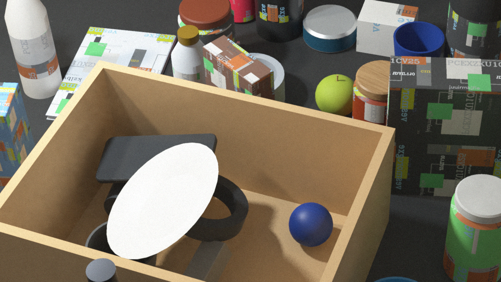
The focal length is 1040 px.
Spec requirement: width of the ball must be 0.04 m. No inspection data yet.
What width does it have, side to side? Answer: roughly 0.06 m
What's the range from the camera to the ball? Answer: roughly 1.31 m
